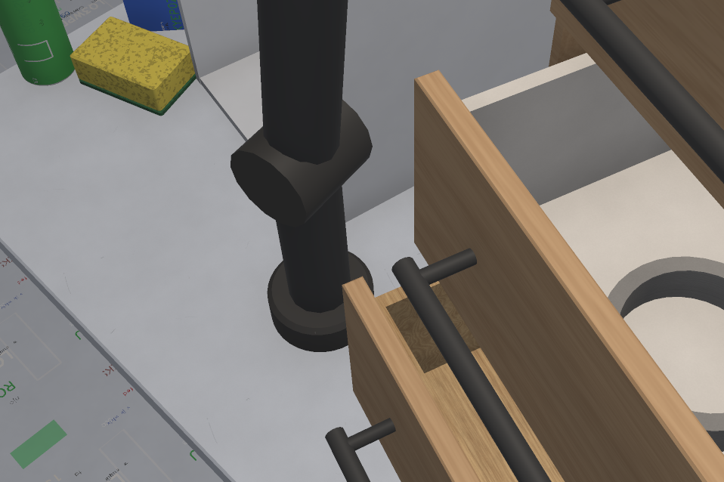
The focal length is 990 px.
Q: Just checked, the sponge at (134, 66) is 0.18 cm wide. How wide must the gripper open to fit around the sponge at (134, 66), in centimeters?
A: 0.18 cm can't be right. It looks like about 7.2 cm.
